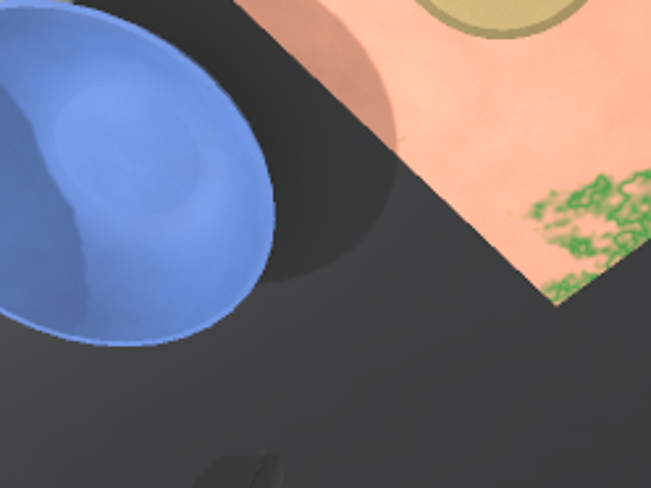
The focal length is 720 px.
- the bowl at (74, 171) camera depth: 40.2cm.
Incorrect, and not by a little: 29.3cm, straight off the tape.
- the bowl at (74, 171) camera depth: 29.3cm.
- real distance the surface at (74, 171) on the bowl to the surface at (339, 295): 10.6cm.
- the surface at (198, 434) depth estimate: 35.5cm.
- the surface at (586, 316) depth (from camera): 27.8cm.
